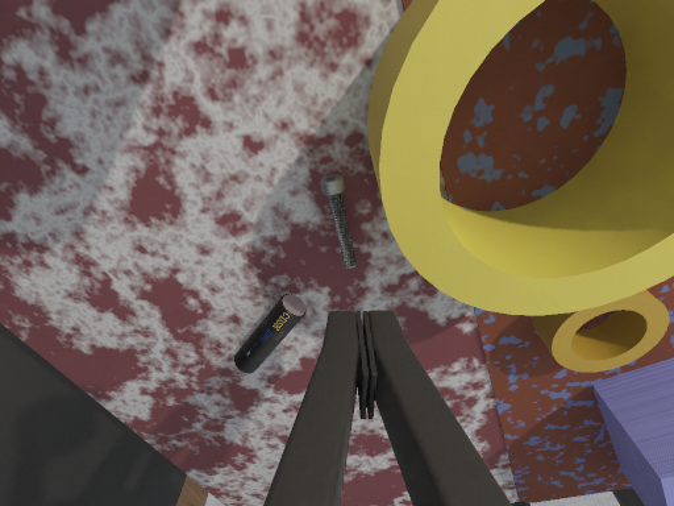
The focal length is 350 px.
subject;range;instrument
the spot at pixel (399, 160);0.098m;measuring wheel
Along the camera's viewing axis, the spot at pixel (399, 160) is 0.098m out.
